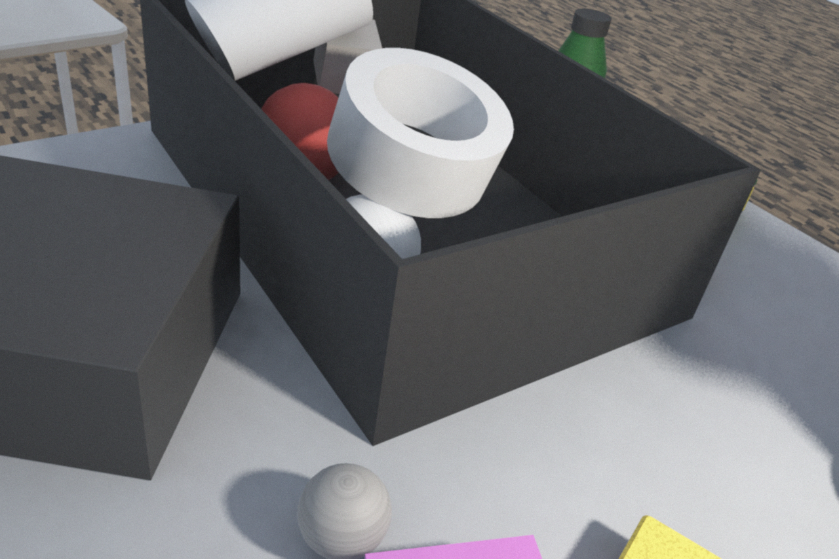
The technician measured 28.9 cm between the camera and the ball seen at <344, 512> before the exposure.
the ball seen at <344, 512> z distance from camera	28.9 cm.
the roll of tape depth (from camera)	38.9 cm.
